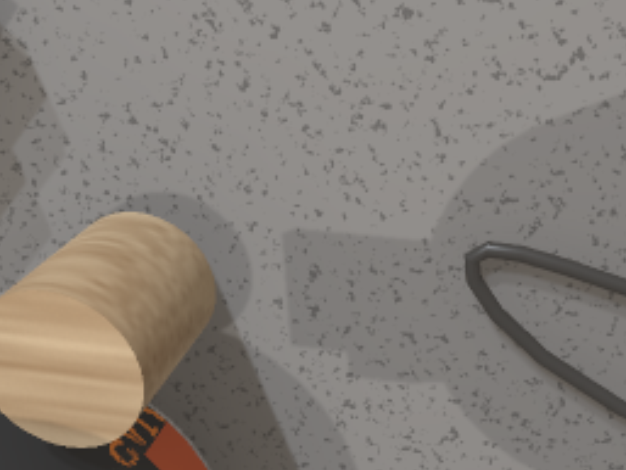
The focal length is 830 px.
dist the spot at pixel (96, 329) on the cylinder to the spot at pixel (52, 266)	15 millimeters
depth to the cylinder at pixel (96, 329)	132 millimeters
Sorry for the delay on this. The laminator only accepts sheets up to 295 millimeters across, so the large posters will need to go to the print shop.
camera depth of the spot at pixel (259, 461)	176 millimeters
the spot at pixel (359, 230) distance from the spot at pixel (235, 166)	25 millimeters
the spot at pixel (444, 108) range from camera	135 millimeters
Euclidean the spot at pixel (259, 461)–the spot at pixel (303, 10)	94 millimeters
